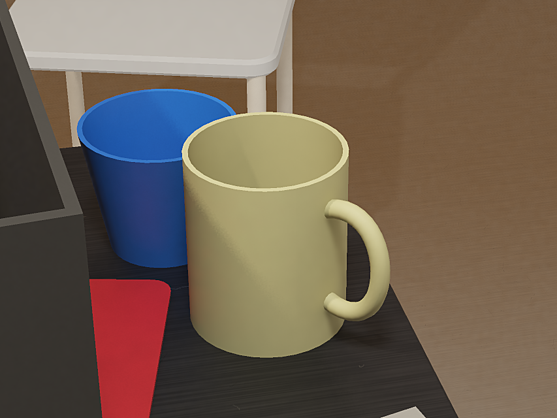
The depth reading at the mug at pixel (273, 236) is 0.7 m.
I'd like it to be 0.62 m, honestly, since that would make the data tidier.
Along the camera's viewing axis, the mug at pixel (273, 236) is 0.7 m out.
